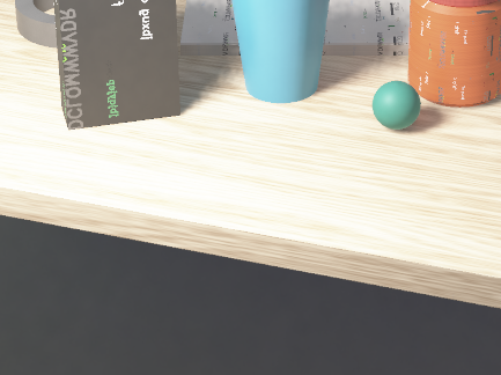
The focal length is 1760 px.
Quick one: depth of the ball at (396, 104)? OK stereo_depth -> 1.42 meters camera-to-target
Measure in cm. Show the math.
Depth = 142.0 cm (from the question)
So the depth is 142.0 cm.
